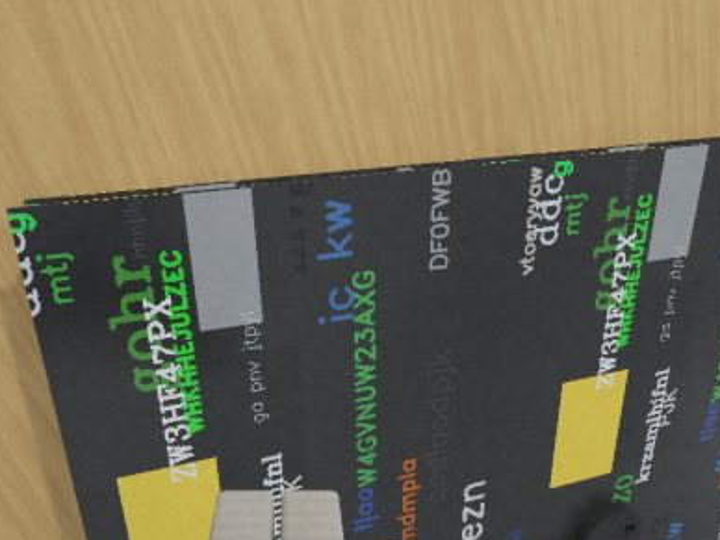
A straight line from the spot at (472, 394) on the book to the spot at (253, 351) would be 55 mm long.
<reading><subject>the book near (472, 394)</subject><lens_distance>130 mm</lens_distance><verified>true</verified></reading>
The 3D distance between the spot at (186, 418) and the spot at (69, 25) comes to 78 mm.
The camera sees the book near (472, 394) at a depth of 130 mm.
